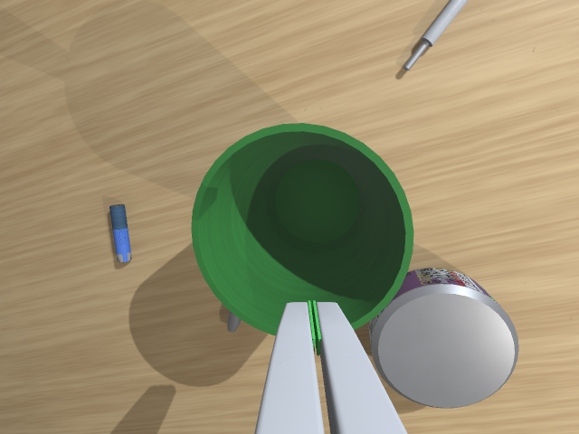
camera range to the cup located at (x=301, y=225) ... 0.227 m
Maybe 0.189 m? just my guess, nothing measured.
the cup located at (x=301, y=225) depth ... 0.227 m
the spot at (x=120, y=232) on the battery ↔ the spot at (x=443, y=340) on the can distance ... 0.235 m
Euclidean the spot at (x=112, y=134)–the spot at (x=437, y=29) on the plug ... 0.228 m
